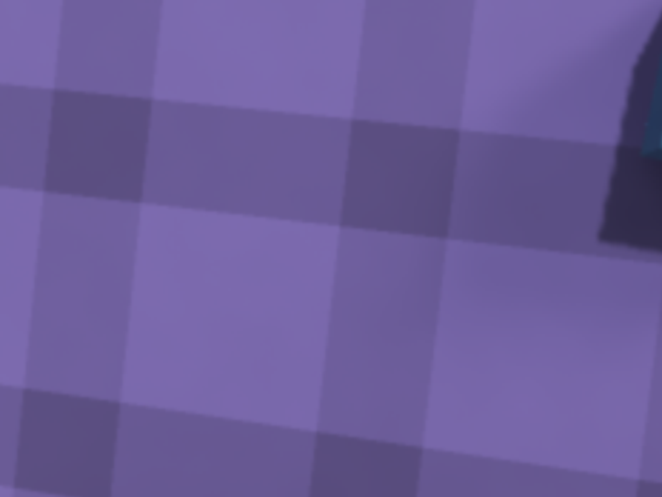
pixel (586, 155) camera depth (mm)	203
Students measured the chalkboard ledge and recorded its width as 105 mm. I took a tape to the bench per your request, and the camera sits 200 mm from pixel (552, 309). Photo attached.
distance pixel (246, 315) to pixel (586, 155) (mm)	69
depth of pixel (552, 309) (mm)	200
